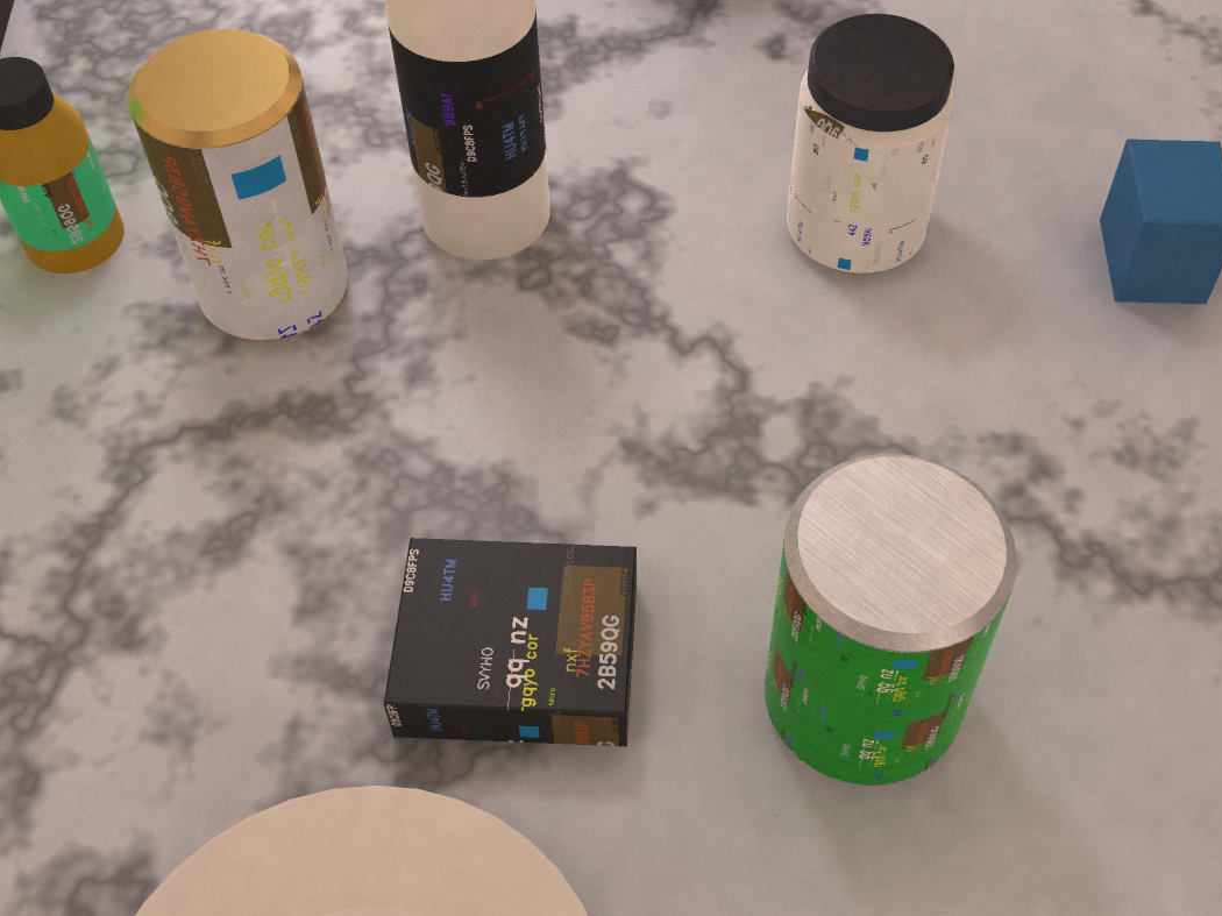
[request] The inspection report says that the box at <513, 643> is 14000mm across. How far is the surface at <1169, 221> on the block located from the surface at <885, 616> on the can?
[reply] 272mm
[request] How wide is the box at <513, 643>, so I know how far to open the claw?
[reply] I think there's been a mix-up: it looks like 86mm, not 14000mm.
